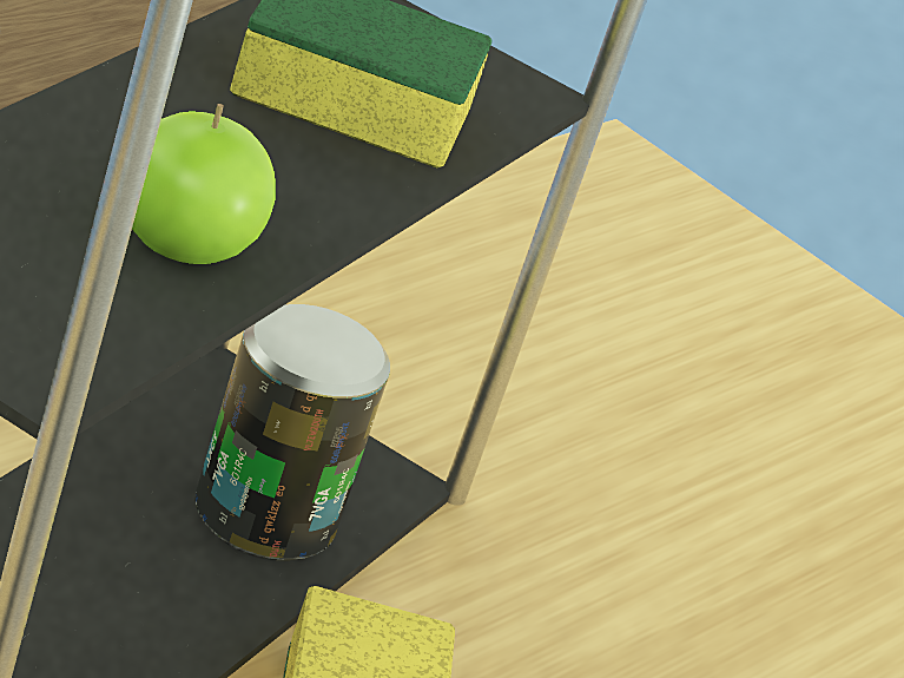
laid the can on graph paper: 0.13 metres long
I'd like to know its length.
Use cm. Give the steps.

Actual size ≈ 13.0 cm, as given
No estimate is needed, so the answer is 13.0 cm.
